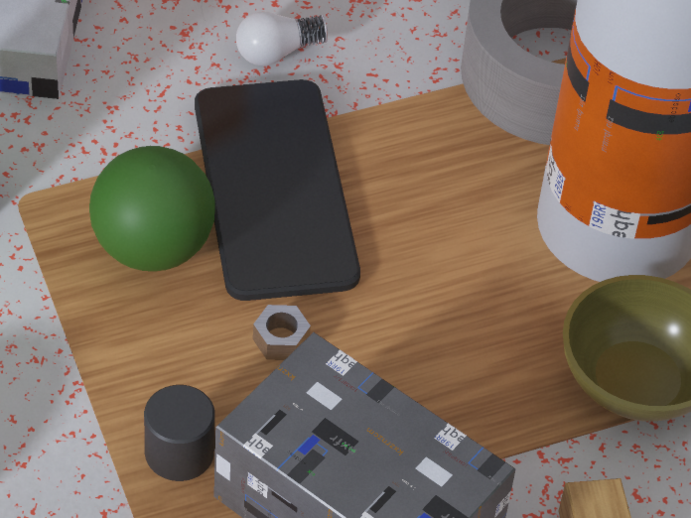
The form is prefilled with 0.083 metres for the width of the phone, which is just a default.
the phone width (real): 0.071 metres
